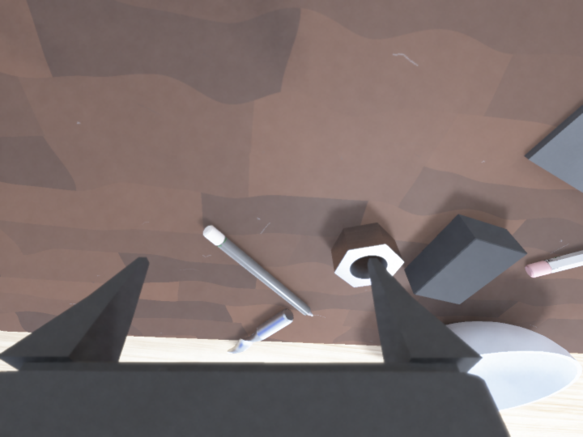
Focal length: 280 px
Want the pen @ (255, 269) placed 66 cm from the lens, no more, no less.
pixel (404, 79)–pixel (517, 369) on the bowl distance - 33 cm
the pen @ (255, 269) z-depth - 20 cm
